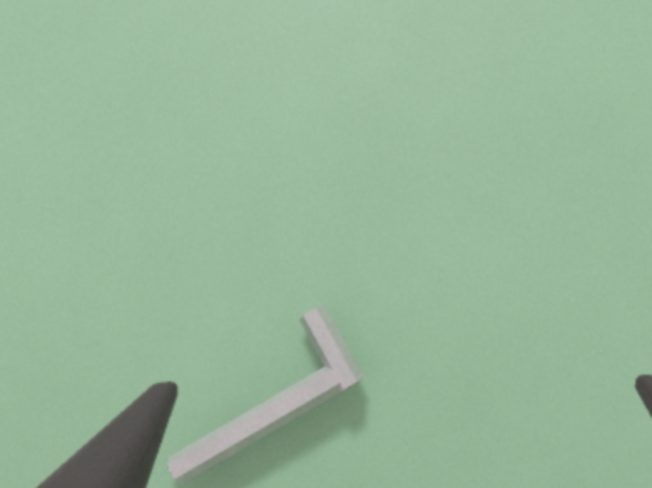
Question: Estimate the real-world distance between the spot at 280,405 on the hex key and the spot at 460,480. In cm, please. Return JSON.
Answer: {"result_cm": 6}

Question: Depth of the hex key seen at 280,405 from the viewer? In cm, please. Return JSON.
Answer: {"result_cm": 22}

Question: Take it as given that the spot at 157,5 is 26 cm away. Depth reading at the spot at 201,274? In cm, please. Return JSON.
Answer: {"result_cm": 24}

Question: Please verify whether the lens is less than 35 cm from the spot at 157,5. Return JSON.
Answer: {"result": true}

